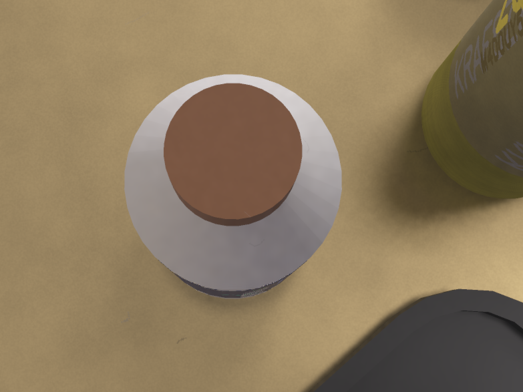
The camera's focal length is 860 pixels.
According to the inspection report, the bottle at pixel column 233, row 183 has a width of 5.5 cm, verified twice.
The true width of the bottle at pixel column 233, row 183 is 5.5 cm.
